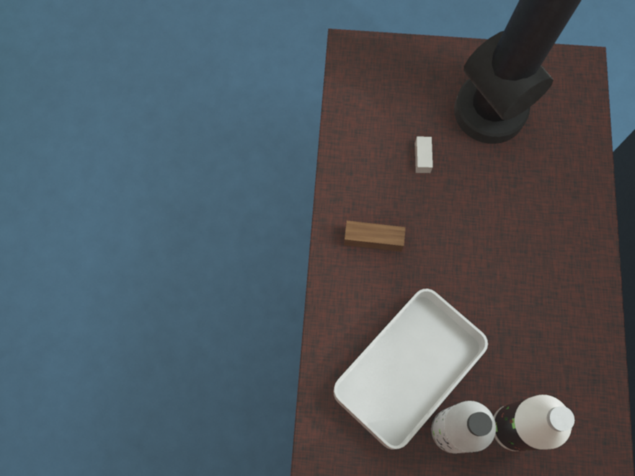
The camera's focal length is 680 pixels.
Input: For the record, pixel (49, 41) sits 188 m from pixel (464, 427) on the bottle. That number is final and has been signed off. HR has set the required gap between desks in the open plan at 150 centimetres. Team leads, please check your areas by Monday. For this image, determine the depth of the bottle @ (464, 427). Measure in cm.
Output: Depth: 89 centimetres.
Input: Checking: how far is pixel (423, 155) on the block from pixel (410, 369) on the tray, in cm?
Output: It comes to 36.2 centimetres.
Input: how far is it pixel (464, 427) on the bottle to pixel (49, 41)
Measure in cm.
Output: It looks closer to 188 centimetres, so I'd double-check that 188 m.
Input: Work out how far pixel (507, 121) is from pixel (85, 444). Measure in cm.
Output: roughly 134.7 centimetres
